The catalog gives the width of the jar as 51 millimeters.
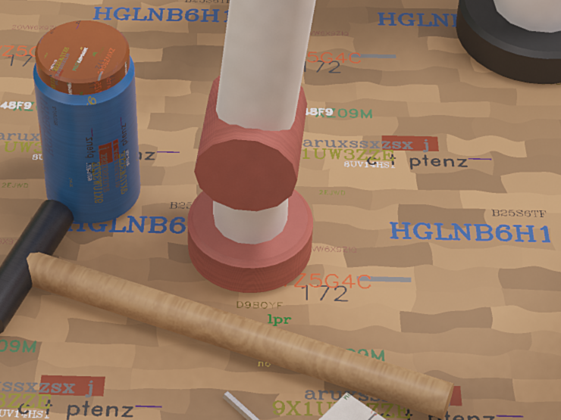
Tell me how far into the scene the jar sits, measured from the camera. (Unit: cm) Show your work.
Physical size ~ 5.1 cm (from the question)
Edge pixels: (38, 127), (136, 116)
Size in the image = sqrt((136 - 38)**2 + (127 - 116)**2) = 99 px
Focal length ~ 1600 px
Depth = focal length * physical size / size in the image = 1600 * 5.1 / 99 = 82.4 cm
